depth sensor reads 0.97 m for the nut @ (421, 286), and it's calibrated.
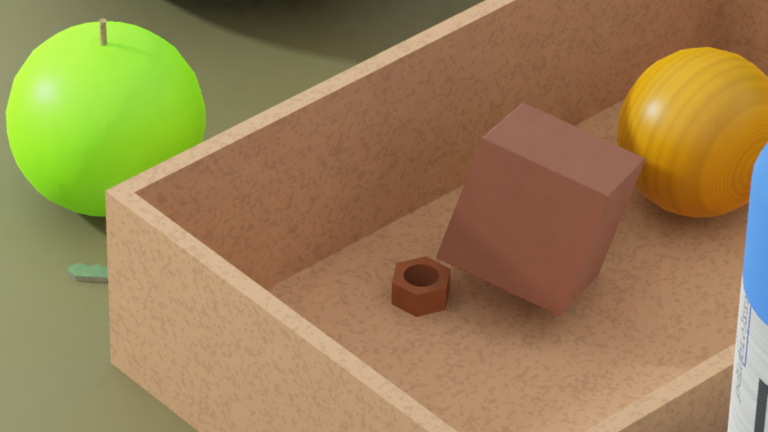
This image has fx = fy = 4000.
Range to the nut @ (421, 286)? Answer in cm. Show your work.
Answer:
Distance ≈ 97.0 cm (from the question)
There's nothing to calculate: the depth is 97.0 cm.
